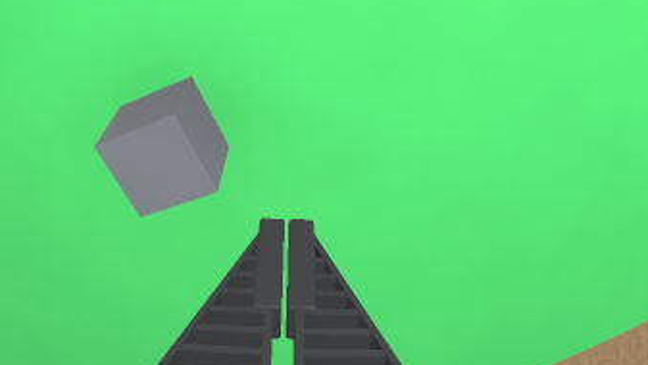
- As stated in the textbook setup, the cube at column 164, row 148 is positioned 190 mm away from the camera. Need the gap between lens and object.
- 190 mm, as you mentioned.
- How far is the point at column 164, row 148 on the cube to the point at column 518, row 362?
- Straight line: 248 mm.
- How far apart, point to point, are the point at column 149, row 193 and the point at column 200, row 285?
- I get 88 mm.
